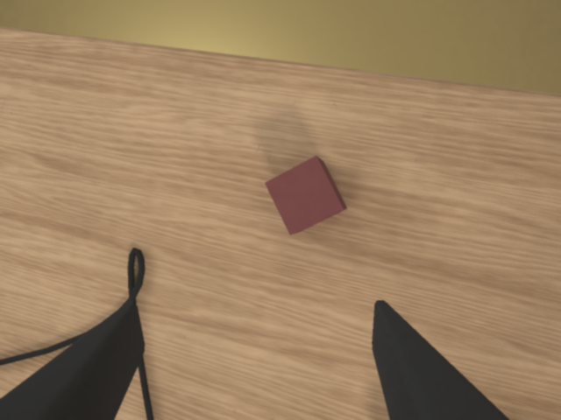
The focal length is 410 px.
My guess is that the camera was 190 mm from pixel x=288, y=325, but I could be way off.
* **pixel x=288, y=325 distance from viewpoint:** 207 mm
